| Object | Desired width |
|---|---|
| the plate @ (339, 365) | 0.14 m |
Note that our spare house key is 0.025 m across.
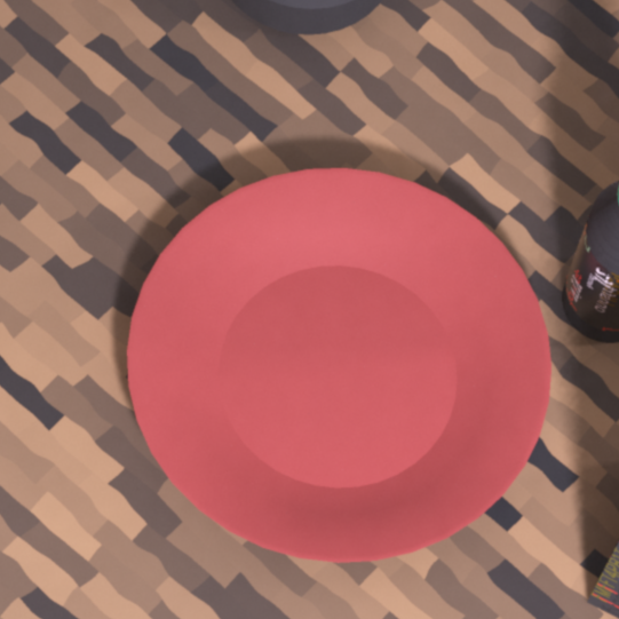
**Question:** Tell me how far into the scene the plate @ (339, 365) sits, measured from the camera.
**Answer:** 1.3 m

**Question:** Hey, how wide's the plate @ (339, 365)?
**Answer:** 0.2 m

